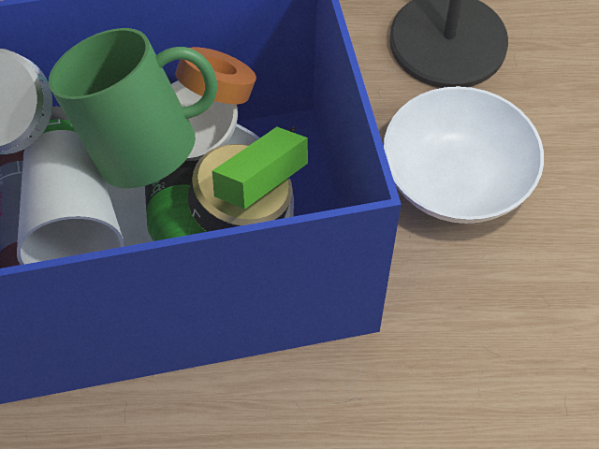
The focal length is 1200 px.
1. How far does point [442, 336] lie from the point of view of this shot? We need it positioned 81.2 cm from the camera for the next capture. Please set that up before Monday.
108.5 cm
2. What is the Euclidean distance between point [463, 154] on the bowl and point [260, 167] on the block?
29.5 cm
